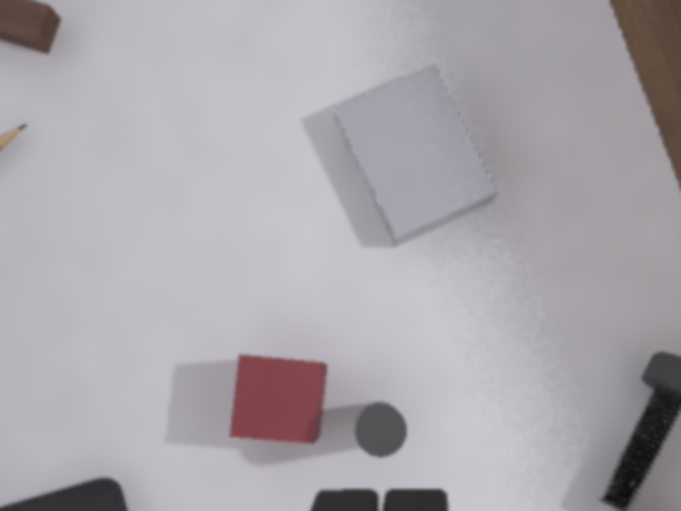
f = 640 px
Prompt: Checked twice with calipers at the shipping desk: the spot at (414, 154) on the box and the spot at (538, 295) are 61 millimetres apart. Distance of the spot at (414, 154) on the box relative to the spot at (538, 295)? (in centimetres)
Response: 6.1 cm

